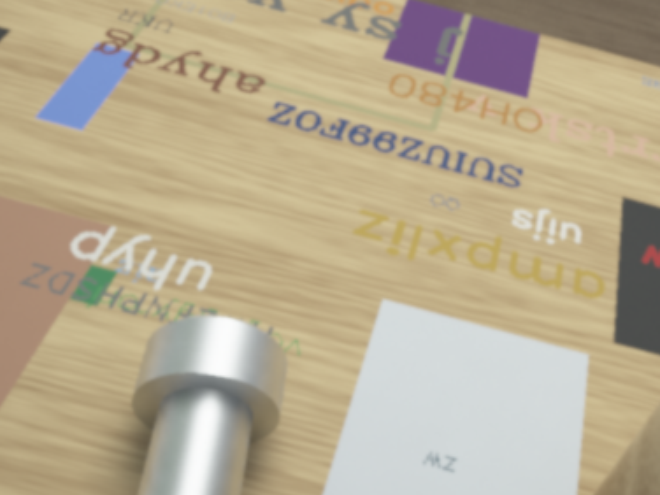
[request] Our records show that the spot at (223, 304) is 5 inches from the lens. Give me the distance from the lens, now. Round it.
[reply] From what you told me, 5 inches.
